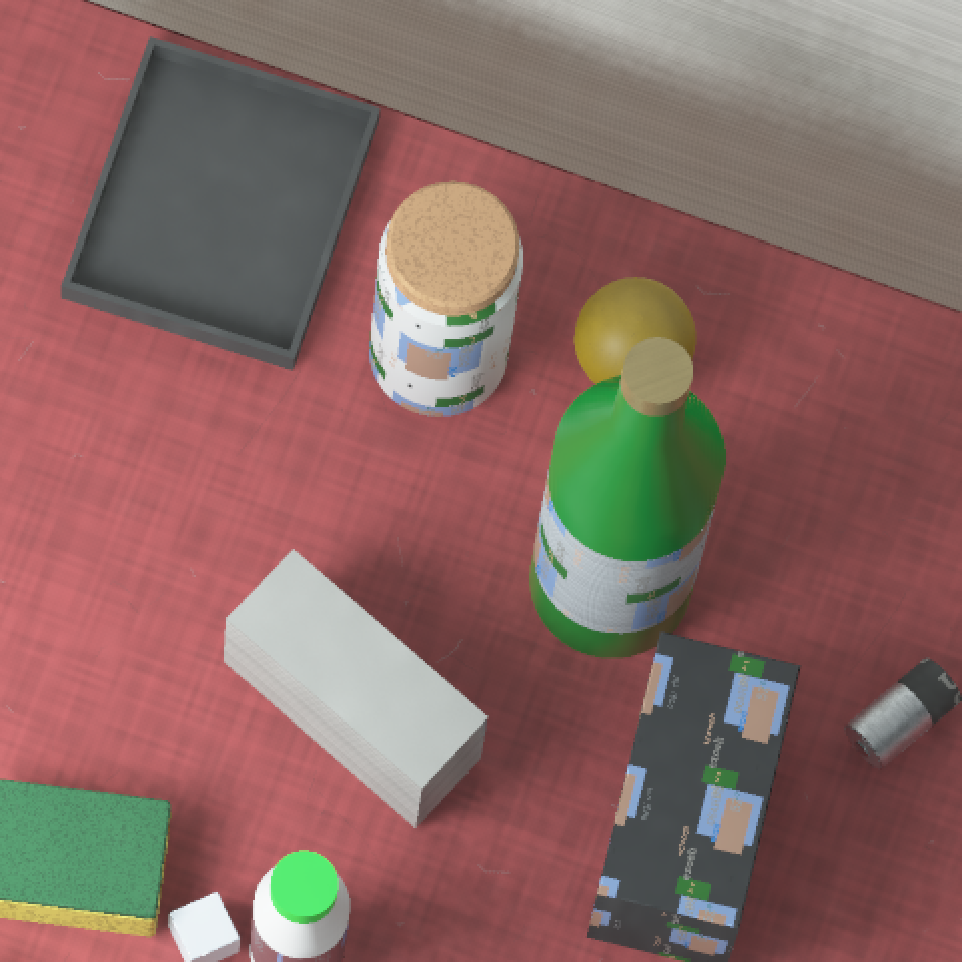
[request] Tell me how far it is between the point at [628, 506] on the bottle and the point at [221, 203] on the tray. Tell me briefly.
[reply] About 1.1 ft, straight-line.
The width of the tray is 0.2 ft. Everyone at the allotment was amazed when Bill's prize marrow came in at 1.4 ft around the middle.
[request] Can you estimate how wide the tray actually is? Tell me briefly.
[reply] 0.2 ft wide.
